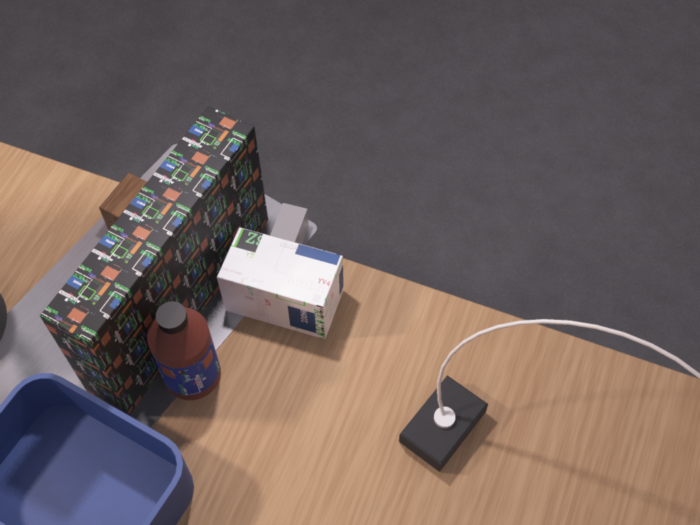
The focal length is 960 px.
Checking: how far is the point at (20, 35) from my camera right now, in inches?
97.2 inches
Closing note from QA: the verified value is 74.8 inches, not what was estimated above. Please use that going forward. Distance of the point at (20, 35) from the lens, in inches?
74.8 inches
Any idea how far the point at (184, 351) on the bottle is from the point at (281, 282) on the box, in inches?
4.1 inches
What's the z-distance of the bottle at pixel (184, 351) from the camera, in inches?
29.3 inches
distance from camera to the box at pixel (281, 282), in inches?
31.5 inches
